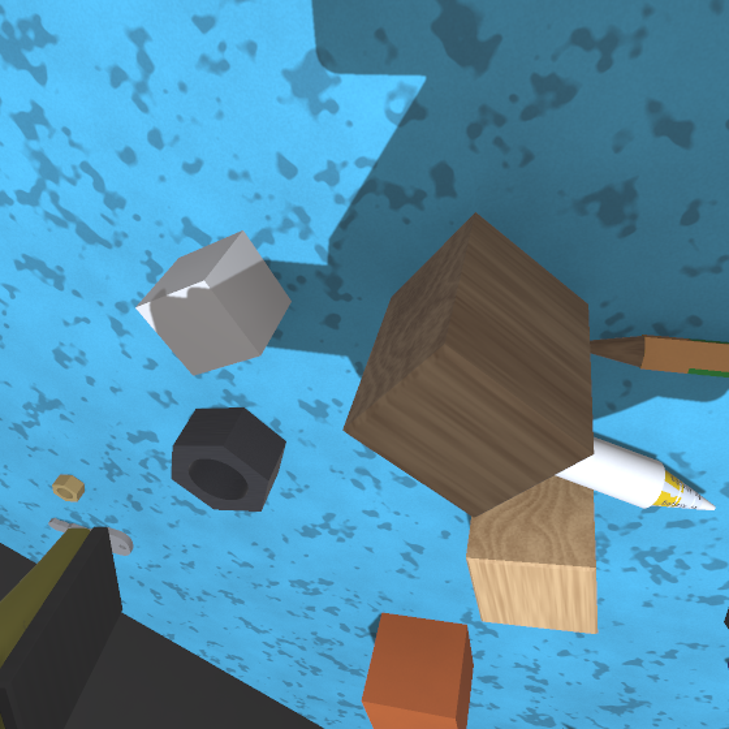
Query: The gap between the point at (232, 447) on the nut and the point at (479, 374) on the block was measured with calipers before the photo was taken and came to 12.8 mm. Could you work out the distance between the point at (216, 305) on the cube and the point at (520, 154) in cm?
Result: 8.8 centimeters
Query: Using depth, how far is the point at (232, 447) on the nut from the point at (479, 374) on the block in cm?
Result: 12.8 mm can't be right. It looks like about 12.8 centimeters.
